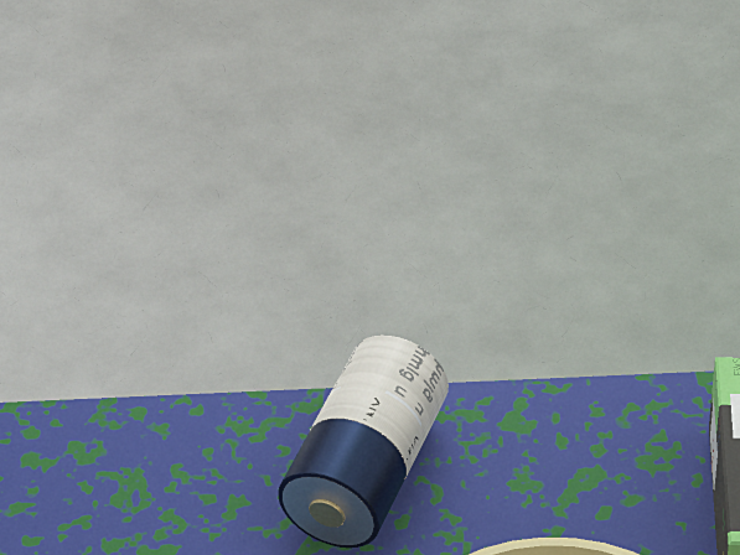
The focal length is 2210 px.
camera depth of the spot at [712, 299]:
191 cm
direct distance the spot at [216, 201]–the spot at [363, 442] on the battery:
138 cm
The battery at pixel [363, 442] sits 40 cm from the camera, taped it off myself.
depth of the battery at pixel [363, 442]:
40 cm
